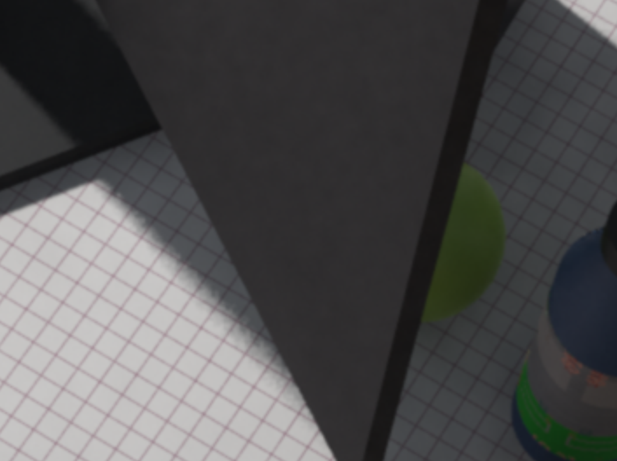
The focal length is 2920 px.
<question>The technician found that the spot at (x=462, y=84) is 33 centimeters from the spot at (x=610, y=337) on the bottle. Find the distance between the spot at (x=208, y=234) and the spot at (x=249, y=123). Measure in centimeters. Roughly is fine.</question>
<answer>~26 centimeters</answer>
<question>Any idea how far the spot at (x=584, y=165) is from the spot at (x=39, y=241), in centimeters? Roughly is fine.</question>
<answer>~24 centimeters</answer>
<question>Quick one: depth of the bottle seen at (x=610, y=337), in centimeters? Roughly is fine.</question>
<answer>~111 centimeters</answer>
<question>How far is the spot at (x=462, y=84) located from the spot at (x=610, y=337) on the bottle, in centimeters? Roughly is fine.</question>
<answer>33 centimeters</answer>
